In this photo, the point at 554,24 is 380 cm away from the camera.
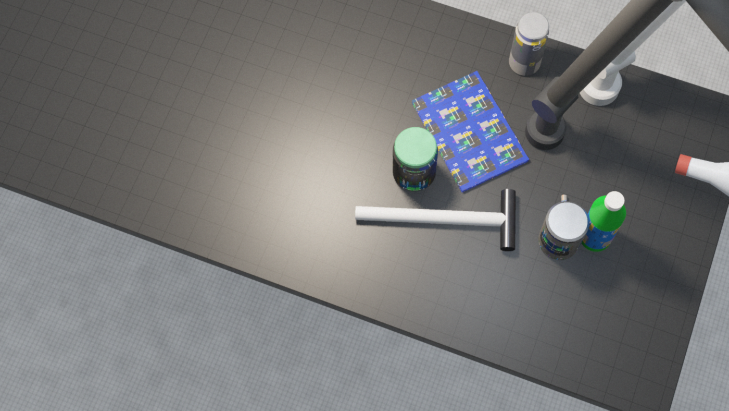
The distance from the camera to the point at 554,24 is 380 cm.
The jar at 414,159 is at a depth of 231 cm.
